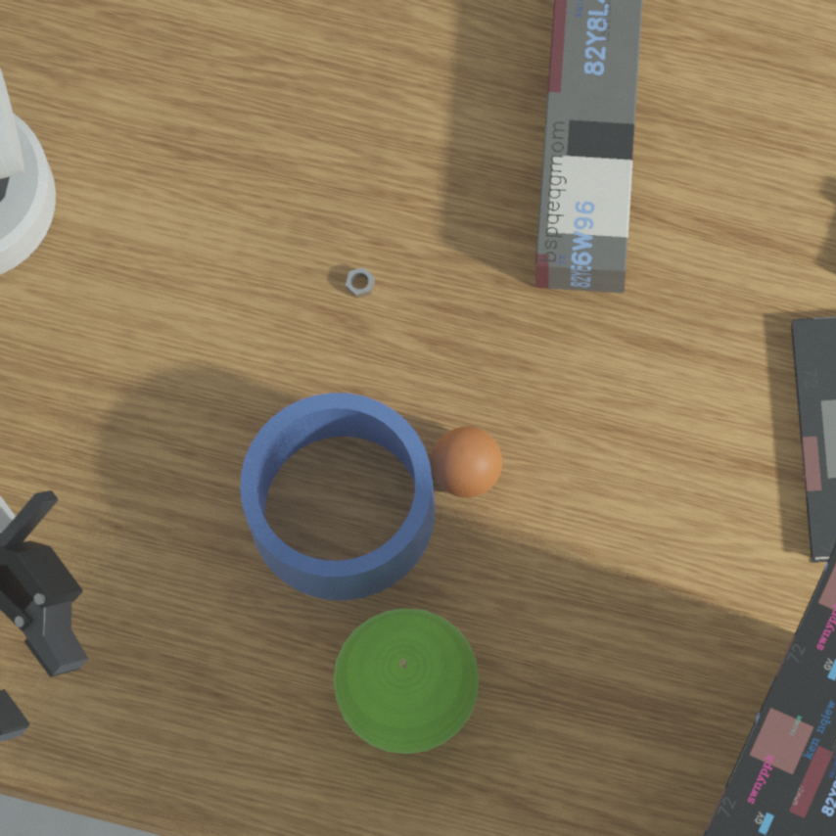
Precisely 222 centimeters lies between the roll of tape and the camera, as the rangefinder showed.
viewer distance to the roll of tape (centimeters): 222
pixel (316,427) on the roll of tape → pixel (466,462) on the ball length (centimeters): 11
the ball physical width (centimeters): 5
